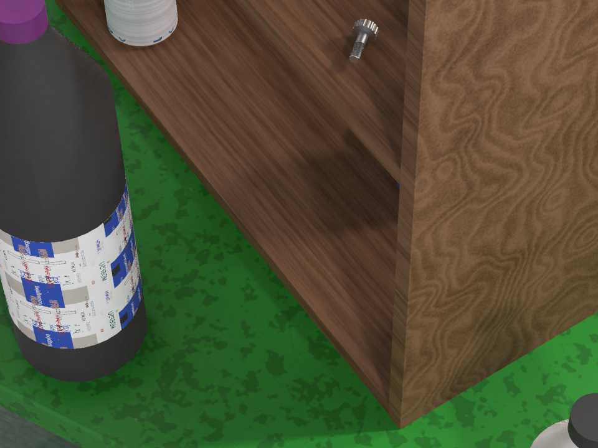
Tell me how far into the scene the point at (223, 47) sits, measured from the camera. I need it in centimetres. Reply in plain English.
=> That's 133.3 cm.
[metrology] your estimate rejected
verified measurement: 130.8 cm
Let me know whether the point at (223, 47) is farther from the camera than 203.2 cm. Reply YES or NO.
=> NO.
